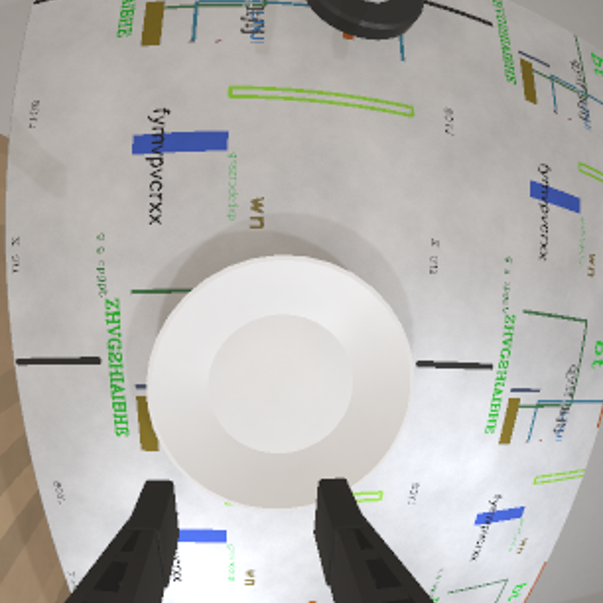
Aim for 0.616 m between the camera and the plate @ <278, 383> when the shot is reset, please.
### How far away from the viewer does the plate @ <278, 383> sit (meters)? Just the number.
0.273

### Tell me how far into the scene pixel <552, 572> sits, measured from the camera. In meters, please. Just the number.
1.555

